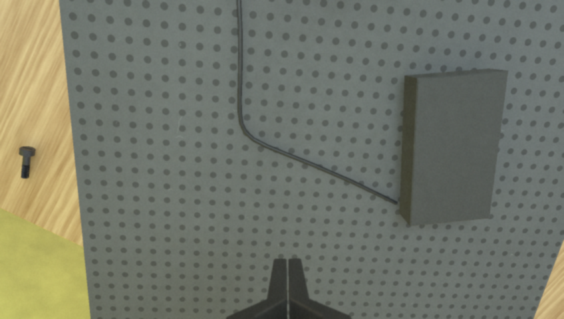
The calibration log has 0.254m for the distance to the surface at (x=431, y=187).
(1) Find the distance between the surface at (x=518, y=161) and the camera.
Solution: The camera is 0.277m from the surface at (x=518, y=161).
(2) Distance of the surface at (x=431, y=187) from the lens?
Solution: It's 0.254m, as stated.
